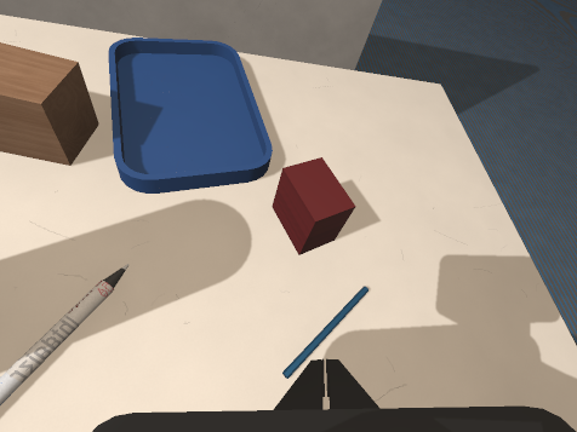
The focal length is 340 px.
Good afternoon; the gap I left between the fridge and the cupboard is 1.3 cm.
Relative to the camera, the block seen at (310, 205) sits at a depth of 18.3 cm.
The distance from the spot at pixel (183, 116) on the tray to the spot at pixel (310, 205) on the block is 13 cm.
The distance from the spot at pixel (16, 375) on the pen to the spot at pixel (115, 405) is 4 cm.
